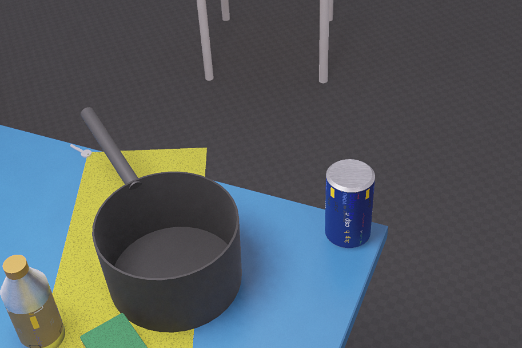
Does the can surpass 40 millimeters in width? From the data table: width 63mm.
yes
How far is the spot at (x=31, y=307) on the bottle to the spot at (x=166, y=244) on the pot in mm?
253 millimeters
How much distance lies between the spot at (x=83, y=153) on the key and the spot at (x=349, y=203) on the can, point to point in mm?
497 millimeters
